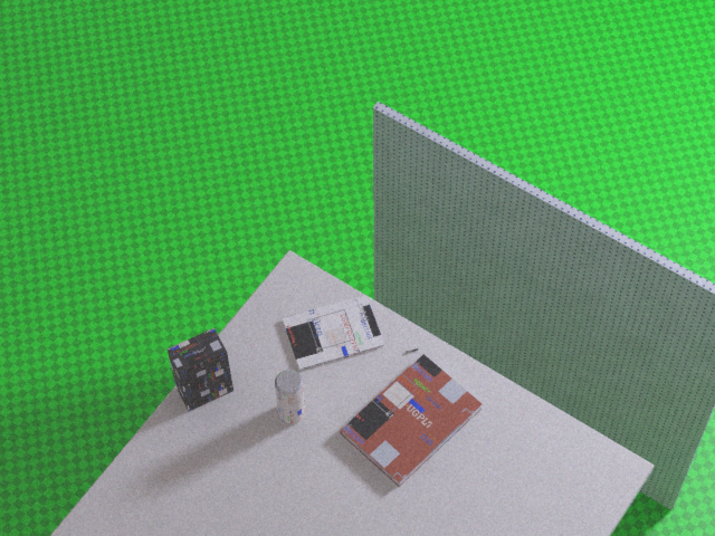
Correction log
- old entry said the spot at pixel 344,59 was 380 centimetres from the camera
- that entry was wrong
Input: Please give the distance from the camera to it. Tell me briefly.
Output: Looks like 467 centimetres.
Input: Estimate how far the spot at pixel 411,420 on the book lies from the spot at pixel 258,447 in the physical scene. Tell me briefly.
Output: roughly 30 centimetres
